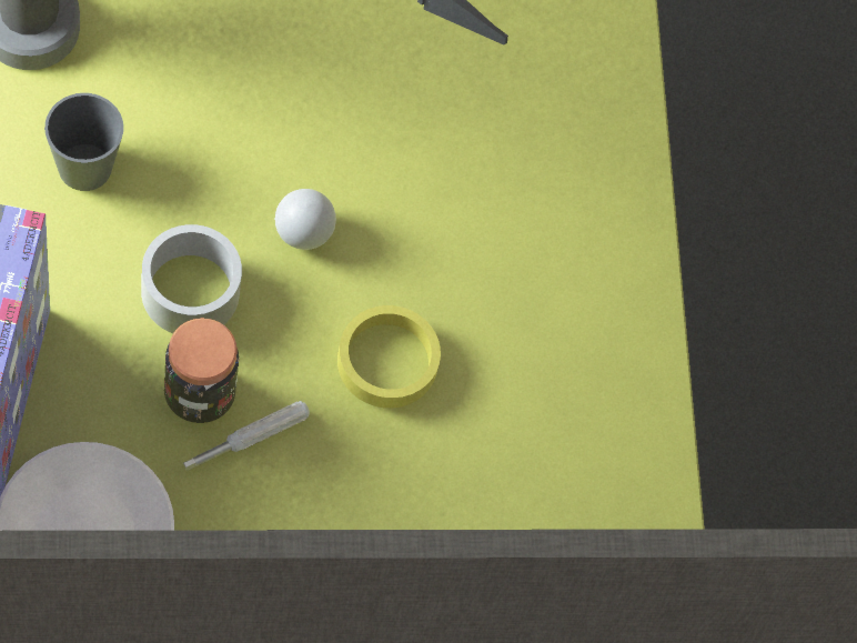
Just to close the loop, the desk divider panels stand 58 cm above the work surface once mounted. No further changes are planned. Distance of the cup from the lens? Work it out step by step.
Physical size: about 6.8 cm
Edge pixels: (48, 142), (120, 142)
Size in pixels = 120 - 48 = 72 px
Focal length: about 2720 px
Distance = focal length * physical size / size in pixels = 2720 * 6.8 / 72 = 256.9 cm
